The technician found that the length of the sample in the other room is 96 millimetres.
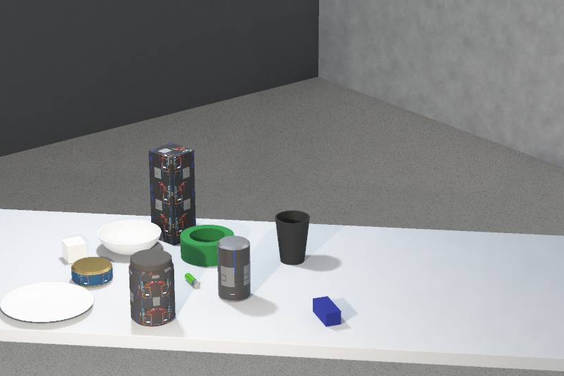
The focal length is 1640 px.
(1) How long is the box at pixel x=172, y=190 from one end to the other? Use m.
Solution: About 0.22 meters, I think.
